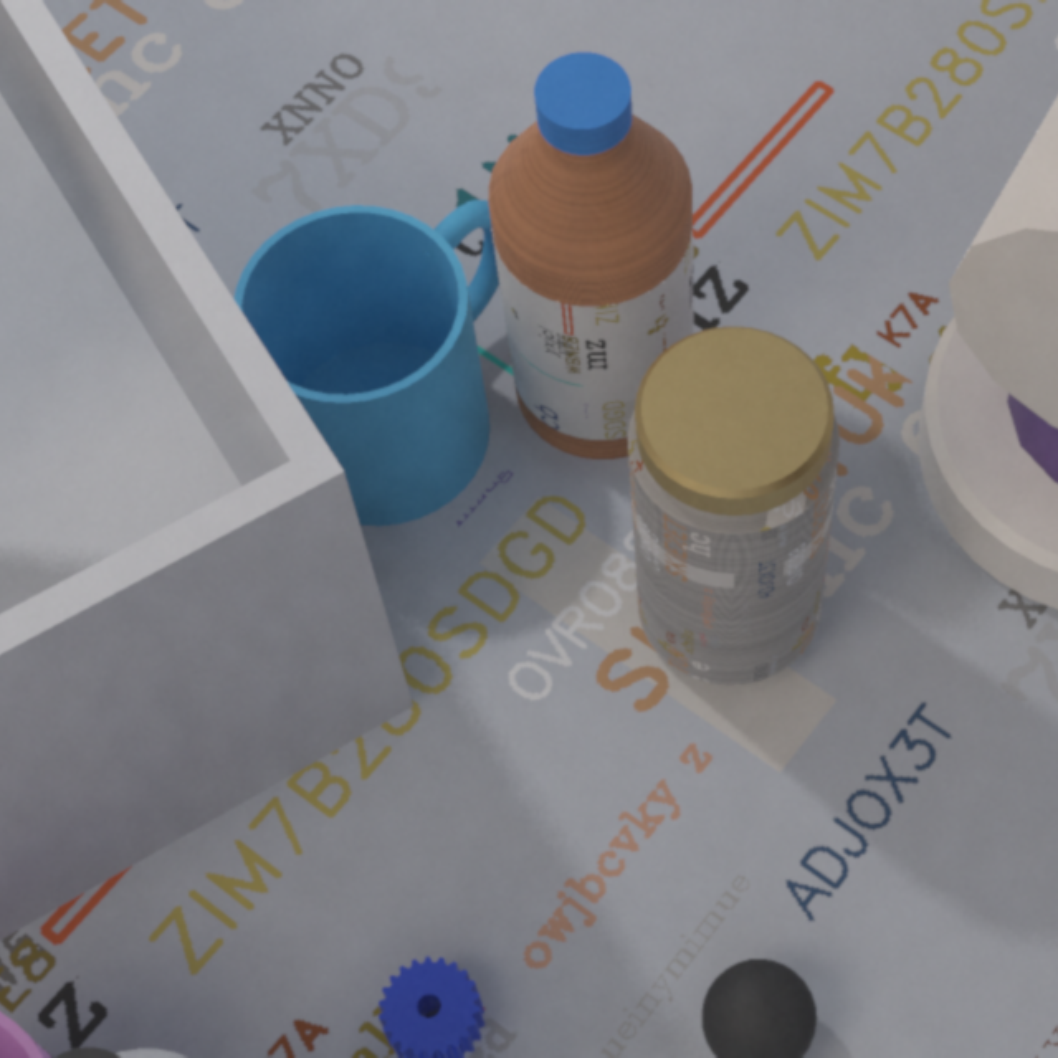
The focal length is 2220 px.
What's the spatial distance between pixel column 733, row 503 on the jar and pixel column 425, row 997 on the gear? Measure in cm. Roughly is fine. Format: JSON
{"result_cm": 19}

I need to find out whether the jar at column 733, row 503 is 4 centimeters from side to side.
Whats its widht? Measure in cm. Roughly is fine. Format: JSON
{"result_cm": 6}

